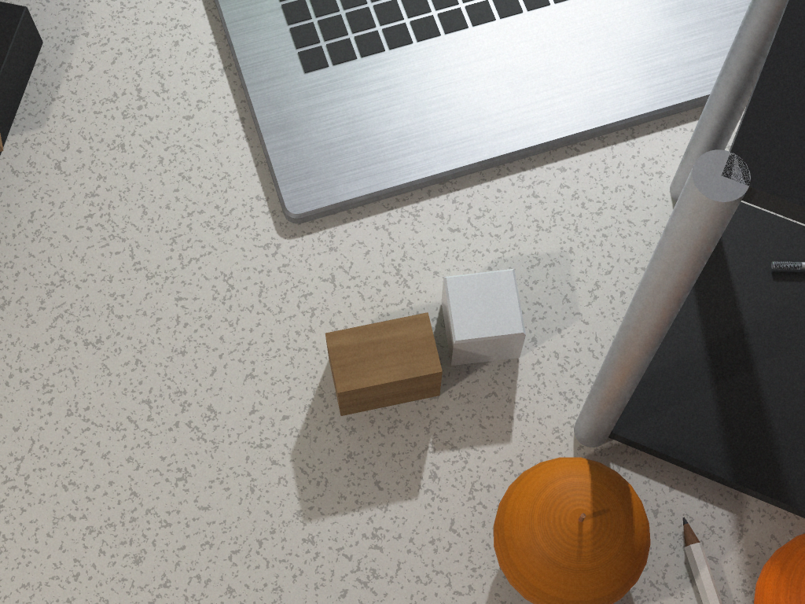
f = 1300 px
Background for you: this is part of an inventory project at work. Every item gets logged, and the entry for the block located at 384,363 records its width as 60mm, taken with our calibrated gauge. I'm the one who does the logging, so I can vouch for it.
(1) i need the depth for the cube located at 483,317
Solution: 740mm
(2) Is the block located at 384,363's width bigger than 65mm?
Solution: no
